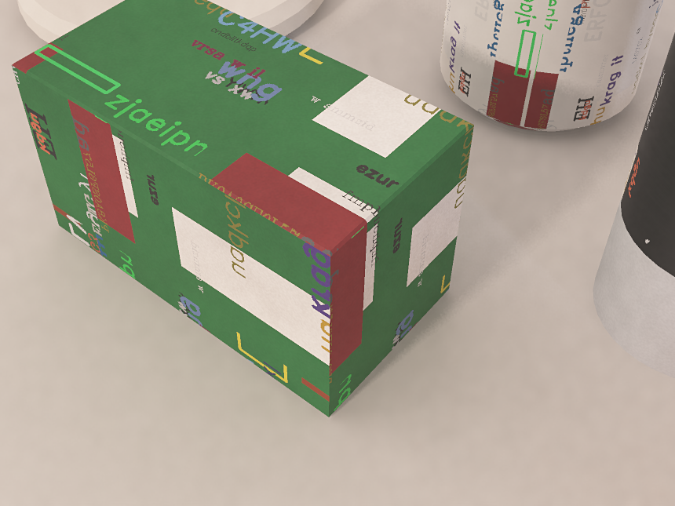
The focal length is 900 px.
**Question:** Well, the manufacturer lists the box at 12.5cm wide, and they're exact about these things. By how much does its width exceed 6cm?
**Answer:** 6.5cm

